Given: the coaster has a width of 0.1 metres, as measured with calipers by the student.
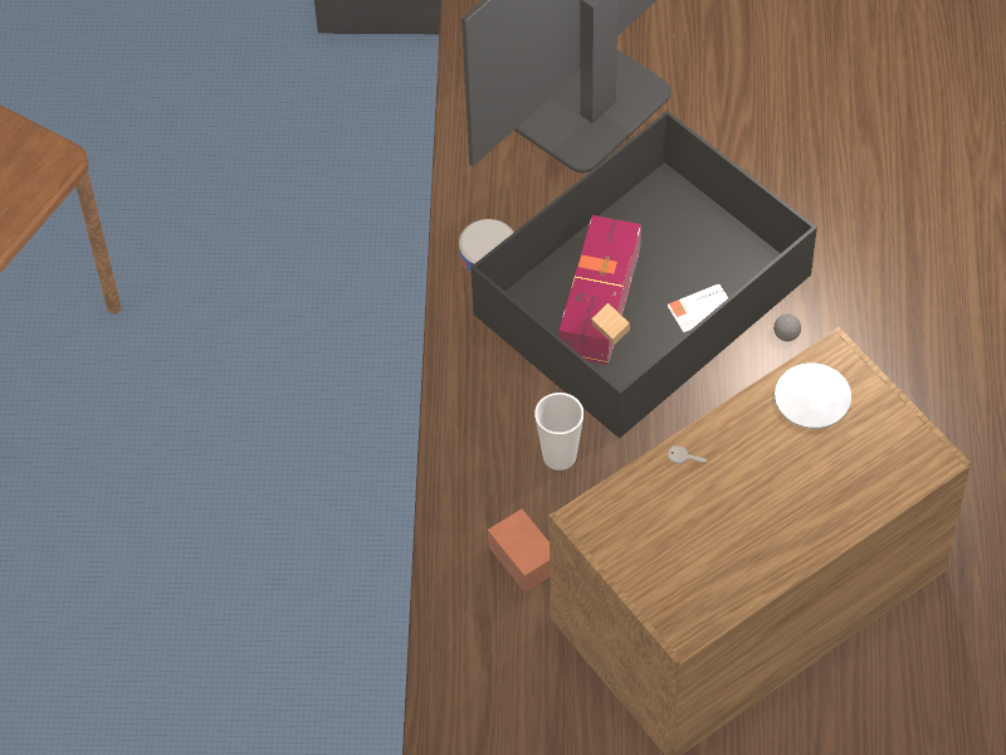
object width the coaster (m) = 0.1
